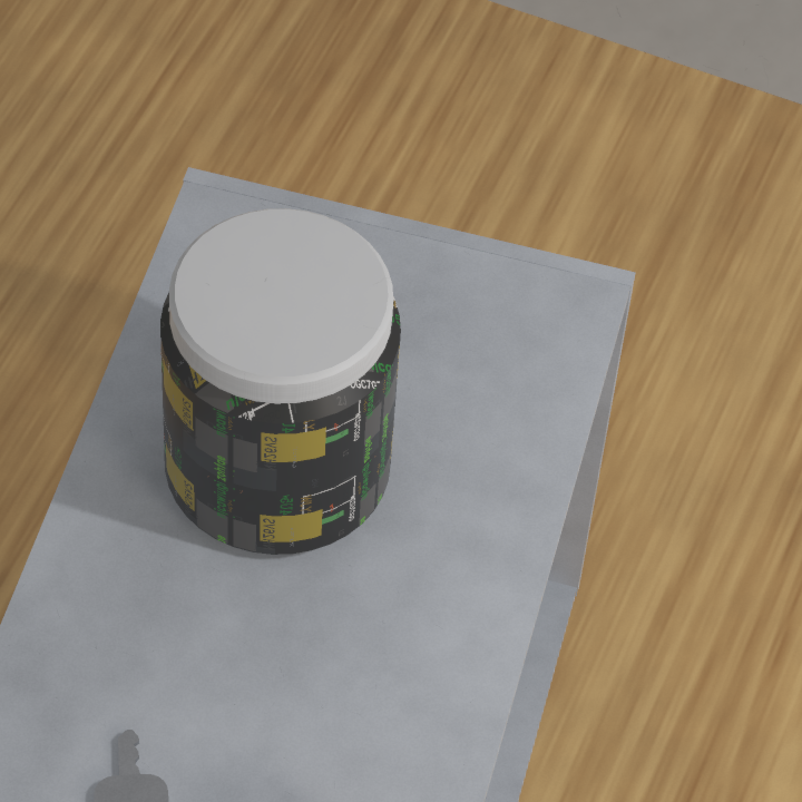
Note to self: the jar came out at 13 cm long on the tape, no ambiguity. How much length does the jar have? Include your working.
Physical size = 13.0 cm (from the question)
There's nothing to calculate: the length is 13.0 cm.
